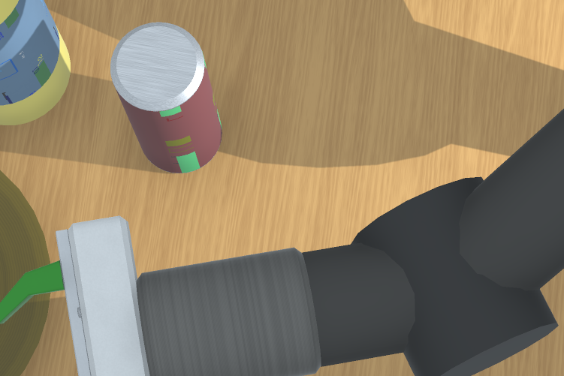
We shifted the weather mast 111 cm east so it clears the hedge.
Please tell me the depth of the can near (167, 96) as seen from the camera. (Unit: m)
0.877 metres

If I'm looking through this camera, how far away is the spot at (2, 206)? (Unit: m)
0.989 metres

